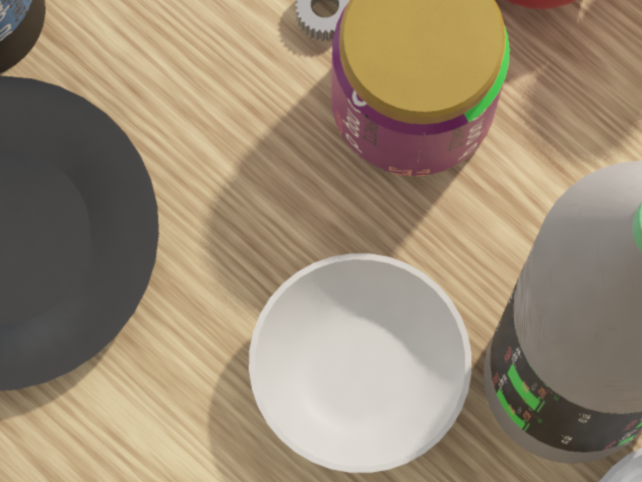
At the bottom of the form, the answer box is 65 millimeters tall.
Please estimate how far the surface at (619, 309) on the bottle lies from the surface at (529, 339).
85 millimeters
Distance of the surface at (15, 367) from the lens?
974 millimeters
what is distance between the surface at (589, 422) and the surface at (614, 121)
221 millimeters
